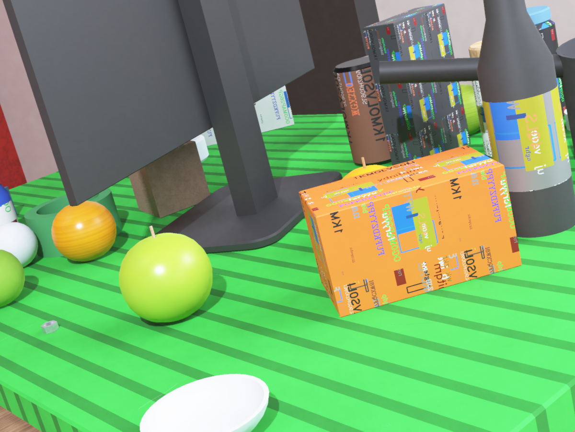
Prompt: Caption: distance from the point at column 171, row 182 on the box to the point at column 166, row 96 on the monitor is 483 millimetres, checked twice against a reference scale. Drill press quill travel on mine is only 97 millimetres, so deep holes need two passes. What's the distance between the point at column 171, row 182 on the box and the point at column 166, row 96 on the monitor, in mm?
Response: 483 millimetres

